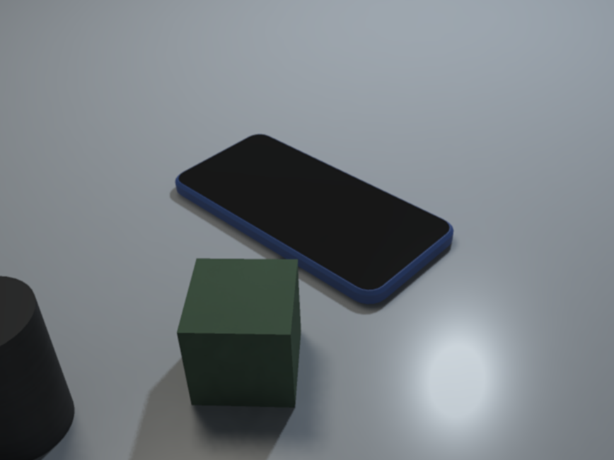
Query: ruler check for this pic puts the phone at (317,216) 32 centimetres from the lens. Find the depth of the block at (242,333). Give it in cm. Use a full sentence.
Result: The camera sees the block at (242,333) at a depth of 23 centimetres.
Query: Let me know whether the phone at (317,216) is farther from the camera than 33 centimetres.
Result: Nope.
